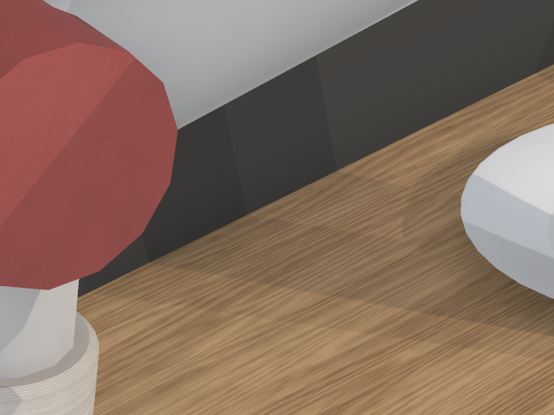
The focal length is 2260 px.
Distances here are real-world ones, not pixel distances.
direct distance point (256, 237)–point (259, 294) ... 2.4 inches
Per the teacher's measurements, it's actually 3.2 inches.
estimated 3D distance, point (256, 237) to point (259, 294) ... 3.2 inches
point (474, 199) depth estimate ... 67.1 inches
